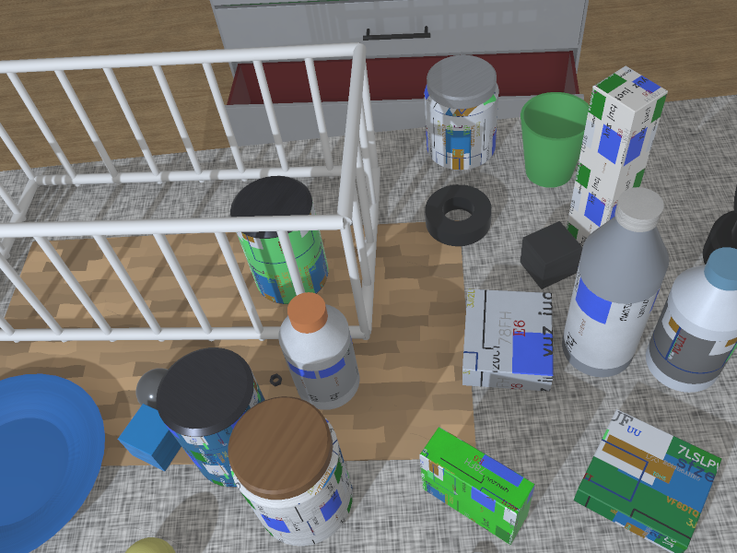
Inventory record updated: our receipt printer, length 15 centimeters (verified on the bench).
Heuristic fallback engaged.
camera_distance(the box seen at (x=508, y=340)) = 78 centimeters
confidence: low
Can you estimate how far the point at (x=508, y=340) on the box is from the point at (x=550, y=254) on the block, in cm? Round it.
10 centimeters

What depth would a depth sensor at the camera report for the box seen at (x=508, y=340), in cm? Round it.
63 centimeters

